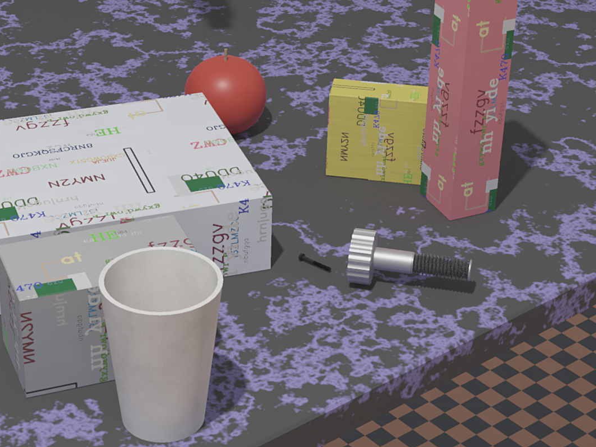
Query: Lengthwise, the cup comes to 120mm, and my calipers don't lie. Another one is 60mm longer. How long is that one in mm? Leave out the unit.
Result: 180
